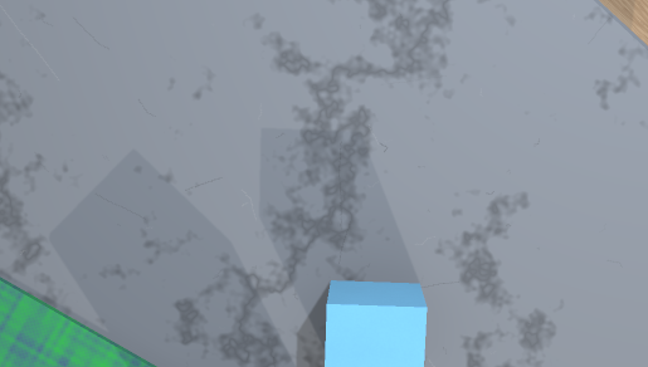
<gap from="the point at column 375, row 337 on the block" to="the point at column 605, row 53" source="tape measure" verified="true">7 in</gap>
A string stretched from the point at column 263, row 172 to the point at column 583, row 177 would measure 6 in.
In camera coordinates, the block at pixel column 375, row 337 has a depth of 11 in.
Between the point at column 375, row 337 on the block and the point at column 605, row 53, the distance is 7 in.
